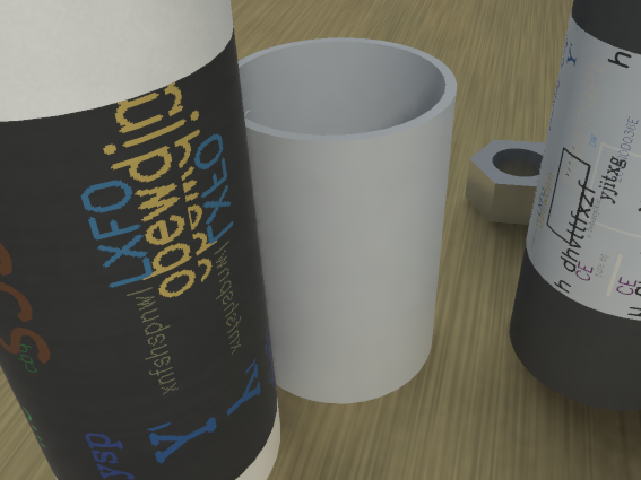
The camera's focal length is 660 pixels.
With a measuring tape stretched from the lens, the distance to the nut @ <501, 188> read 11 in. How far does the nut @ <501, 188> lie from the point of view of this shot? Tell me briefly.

The nut @ <501, 188> is at a depth of 11 in.

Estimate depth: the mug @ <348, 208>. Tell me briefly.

The range from the camera to the mug @ <348, 208> is 6.6 in.

